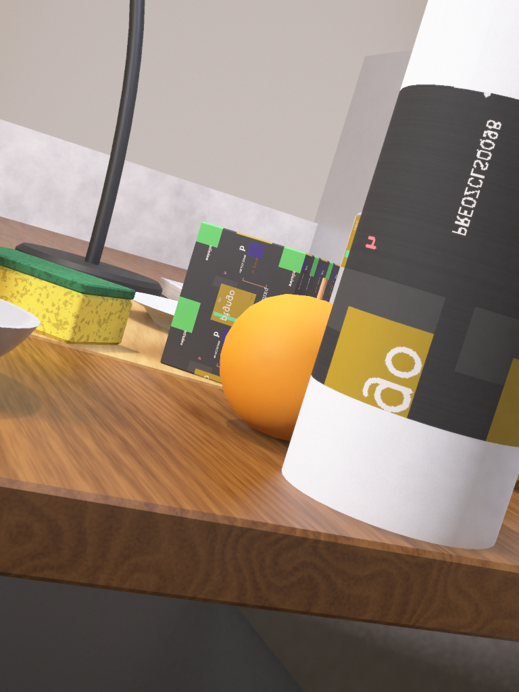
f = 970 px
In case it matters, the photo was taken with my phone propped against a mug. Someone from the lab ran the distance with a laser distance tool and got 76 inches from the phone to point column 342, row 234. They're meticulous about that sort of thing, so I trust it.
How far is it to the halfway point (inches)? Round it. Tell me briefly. It works out to 38 inches.
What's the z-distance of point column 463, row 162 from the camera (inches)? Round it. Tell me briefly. Measured from the camera, point column 463, row 162 is 13 inches away.
